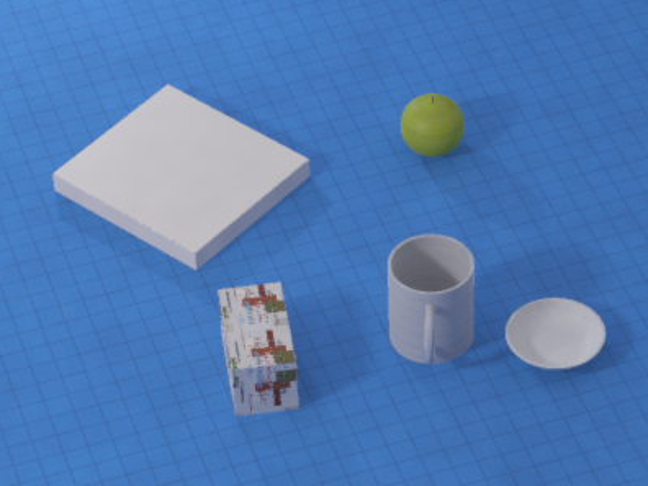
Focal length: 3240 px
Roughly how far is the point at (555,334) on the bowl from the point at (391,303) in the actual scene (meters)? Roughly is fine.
Roughly 0.2 metres in a straight line.
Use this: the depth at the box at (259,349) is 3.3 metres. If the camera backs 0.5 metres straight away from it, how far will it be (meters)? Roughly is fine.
That would be 3.8 metres.
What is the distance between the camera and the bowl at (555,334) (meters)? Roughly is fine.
Depth: 3.4 metres.
